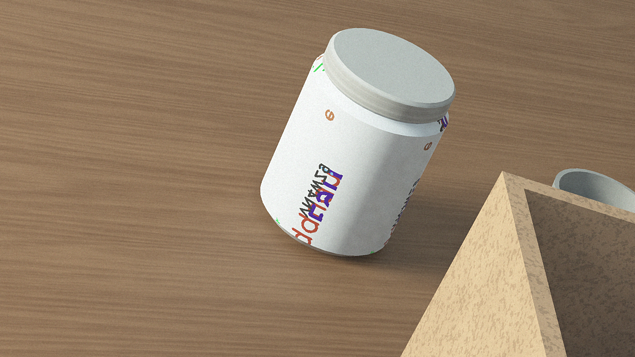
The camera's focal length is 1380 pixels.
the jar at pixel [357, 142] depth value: 786 mm.
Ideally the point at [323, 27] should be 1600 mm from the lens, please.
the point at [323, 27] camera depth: 1083 mm.
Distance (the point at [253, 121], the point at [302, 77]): 90 mm.
